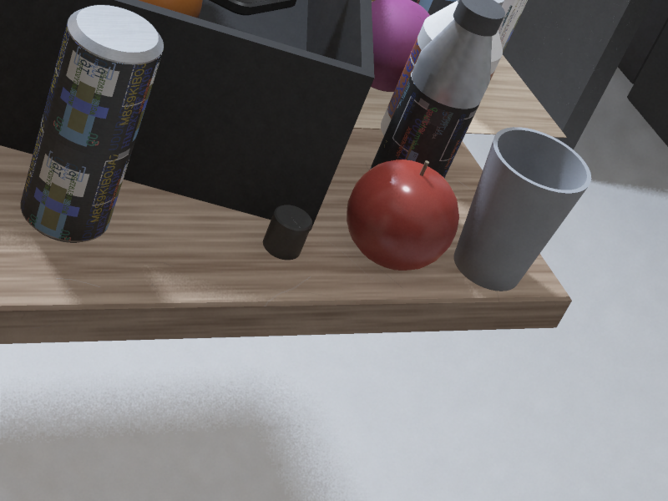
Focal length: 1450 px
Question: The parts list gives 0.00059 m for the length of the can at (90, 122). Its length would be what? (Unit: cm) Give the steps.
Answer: 0.00059 m can't be right, so I'll go by the picture.
Distance: about 81.6 cm
Opposite edges: (60, 240), (122, 8)
Size in pixels = sqrt((122 - 60)^2 + (240 - 8)^2) = 240 px
Physical size = distance * size in pixels / focal length = 81.6 * 240 / 1450 = 13.5 cm
